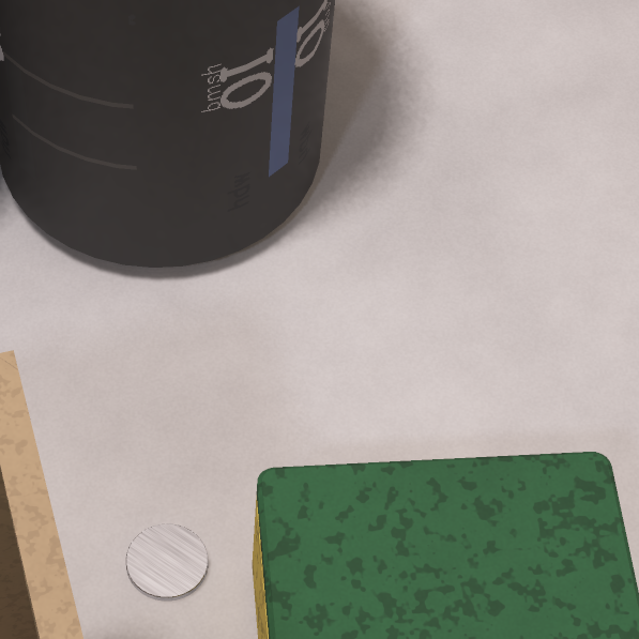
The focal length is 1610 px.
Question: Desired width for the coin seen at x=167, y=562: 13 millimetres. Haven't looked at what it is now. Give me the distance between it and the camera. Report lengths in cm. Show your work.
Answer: True span ≈ 1.8 cm
Endpoints: (126, 556), (206, 568)
Span in the image = √((206 - 126)² + (568 - 556)²) = 81 px
Depth = focal length × true span / span in the image = 1610 × 1.8 / 81 = 35.8 cm
